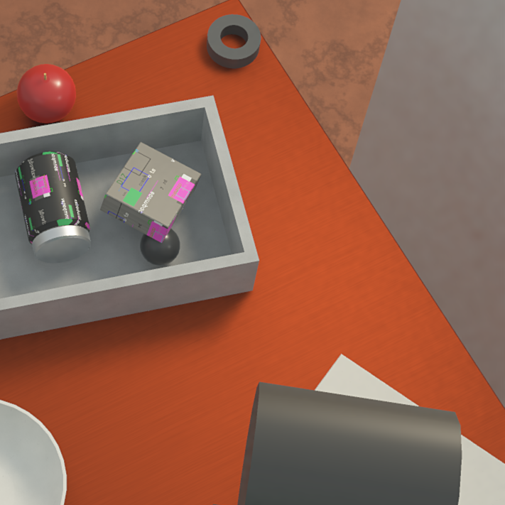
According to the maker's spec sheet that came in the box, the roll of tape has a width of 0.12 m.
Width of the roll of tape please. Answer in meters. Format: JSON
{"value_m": 0.12}

